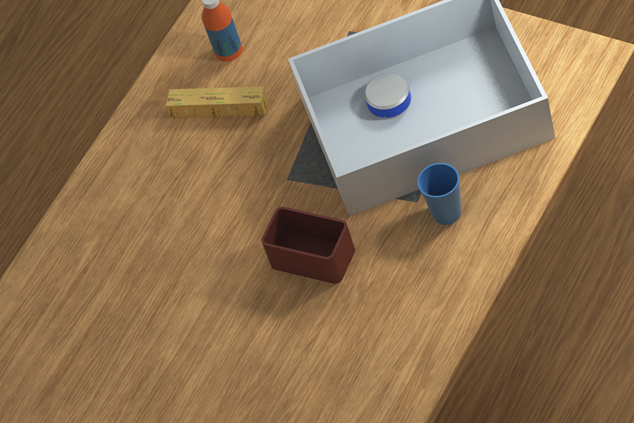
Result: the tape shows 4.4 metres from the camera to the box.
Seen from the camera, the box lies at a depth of 4.4 metres.
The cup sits 4.18 metres from the camera.
